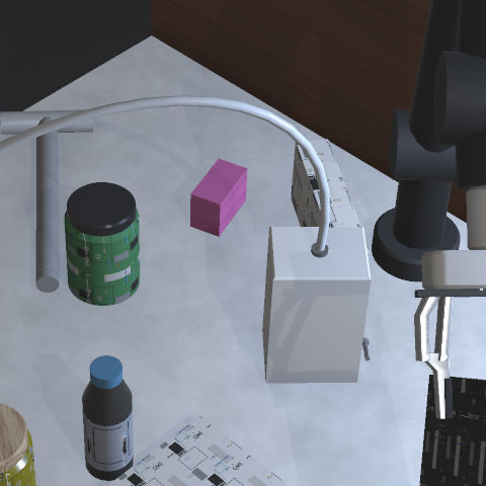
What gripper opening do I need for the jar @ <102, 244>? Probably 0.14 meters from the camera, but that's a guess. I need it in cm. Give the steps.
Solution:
Depth ≈ 163.0 cm
Edges: (66, 244), (139, 244)
Size in the image = 139 - 66 = 73 px
Focal length ≈ 1540 px
Actual size = depth * size in the image / focal length = 163.0 * 73 / 1540 = 7.7 cm
